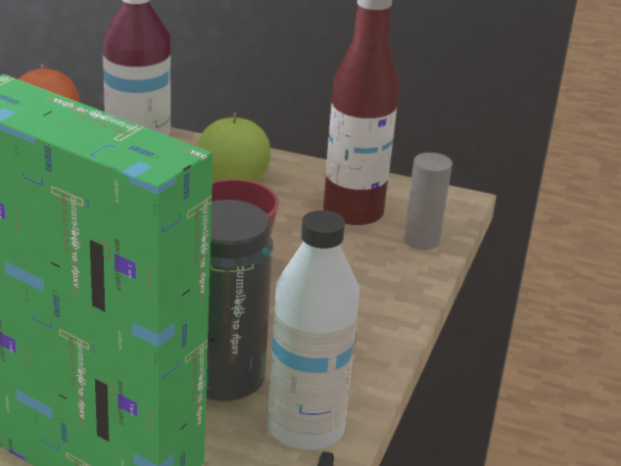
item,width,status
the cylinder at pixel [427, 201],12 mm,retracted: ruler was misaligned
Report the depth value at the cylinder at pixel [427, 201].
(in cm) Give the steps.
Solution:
Physical size ≈ 3.3 cm
Edges: (409, 198), (445, 203)
Size in the image = √((445 - 409)² + (203 - 198)²) = 36 px
Focal length ≈ 1300 px
Depth = focal length · physical size / size in the image = 1300 · 3.3 / 36 = 119.2 cm
